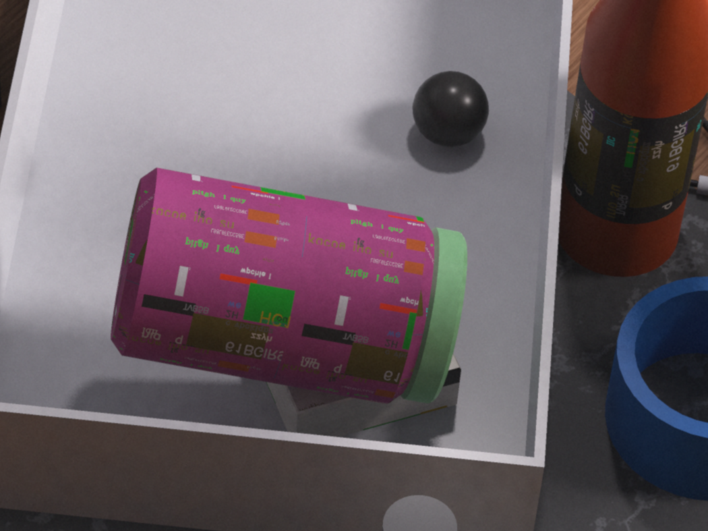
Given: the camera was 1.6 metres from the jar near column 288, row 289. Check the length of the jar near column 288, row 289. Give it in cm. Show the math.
Depth = 160.0 cm (as stated)
Endpoints: (122, 258), (460, 320)
Span in pixels = √((460 − 122)² + (320 − 258)²) = 344 px
Focal length ≈ 3030 px
True span = depth × span in pixels / focal length = 160.0 × 344 / 3030 = 18.2 cm
